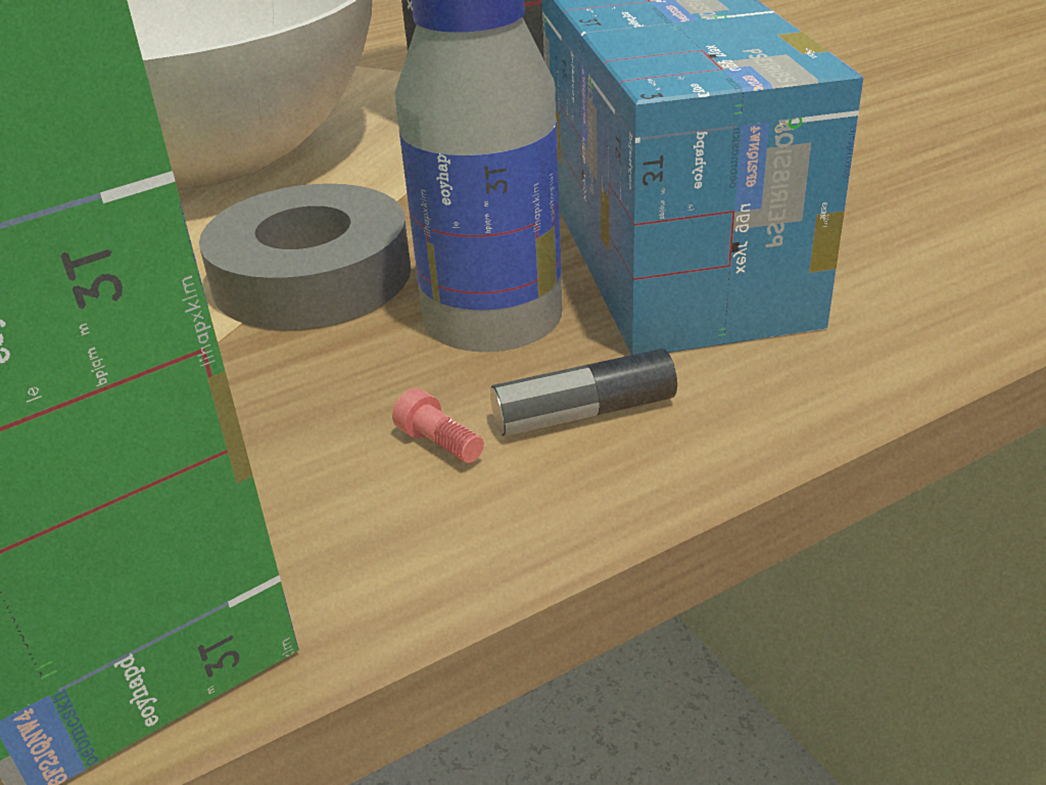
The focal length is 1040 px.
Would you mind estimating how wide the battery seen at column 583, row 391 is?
14 mm
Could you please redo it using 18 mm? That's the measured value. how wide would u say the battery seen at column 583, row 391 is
18 mm
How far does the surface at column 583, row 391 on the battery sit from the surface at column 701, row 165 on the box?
89 mm
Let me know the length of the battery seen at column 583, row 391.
67 mm
